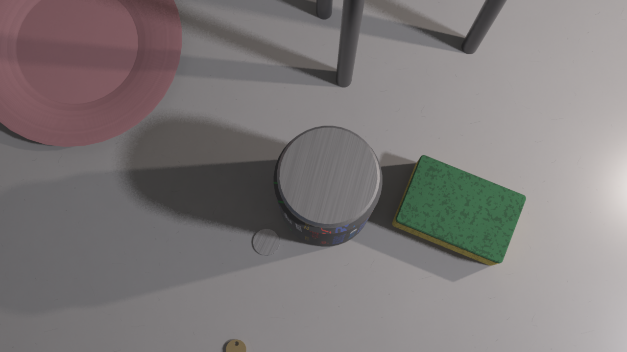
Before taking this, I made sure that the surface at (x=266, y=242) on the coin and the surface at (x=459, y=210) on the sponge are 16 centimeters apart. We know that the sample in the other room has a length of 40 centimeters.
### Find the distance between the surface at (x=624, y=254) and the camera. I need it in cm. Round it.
71

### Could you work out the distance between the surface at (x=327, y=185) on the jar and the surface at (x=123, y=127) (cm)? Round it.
22

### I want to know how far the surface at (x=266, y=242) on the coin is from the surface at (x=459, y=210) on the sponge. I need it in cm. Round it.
16

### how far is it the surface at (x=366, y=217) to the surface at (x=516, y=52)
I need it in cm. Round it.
24

